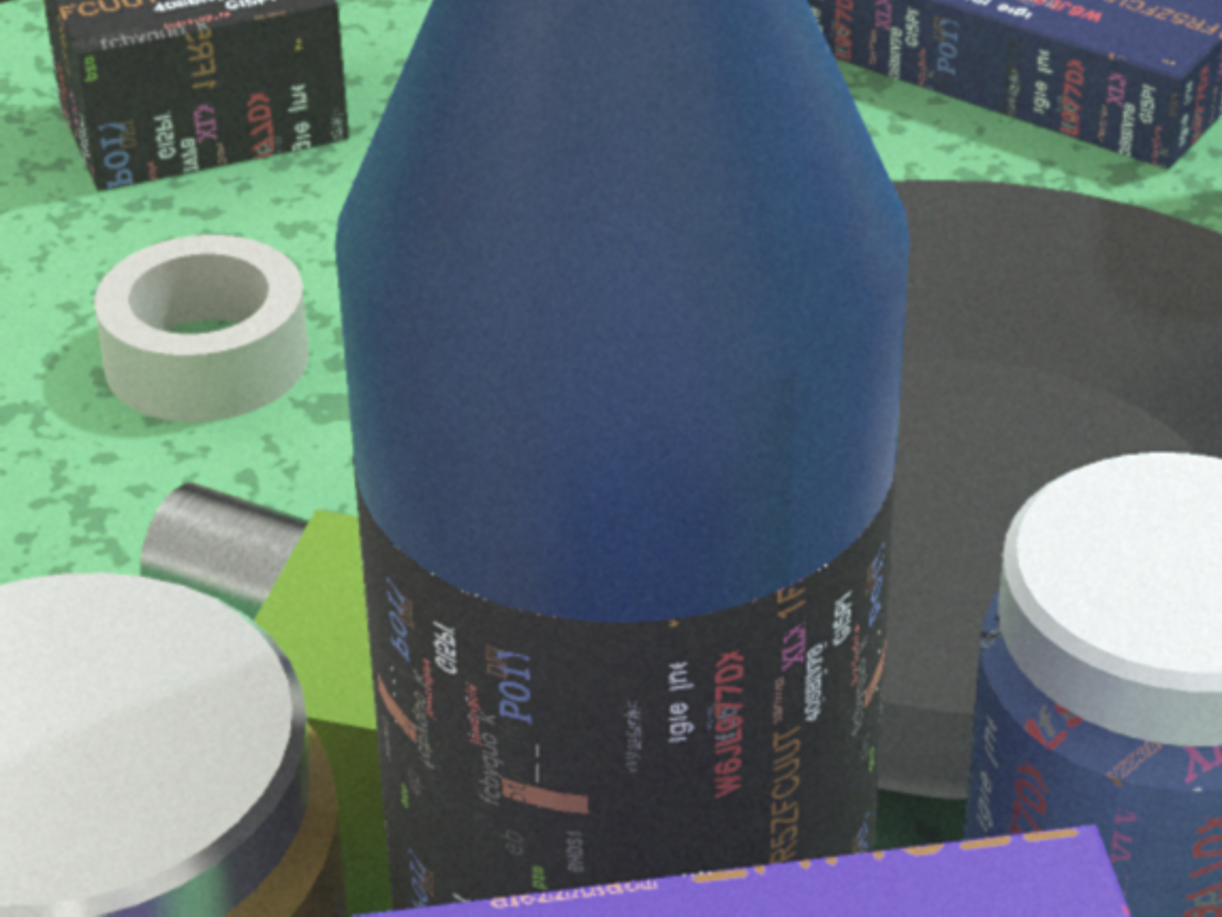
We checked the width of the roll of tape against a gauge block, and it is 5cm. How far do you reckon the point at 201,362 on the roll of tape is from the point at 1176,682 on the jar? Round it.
31cm

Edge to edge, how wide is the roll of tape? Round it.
5cm

